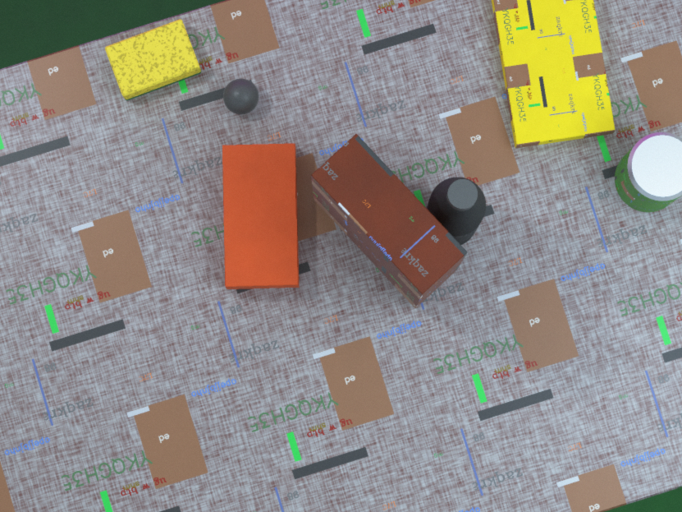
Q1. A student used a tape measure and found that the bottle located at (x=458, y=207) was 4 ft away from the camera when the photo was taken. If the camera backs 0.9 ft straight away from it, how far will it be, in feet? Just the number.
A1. 4.9

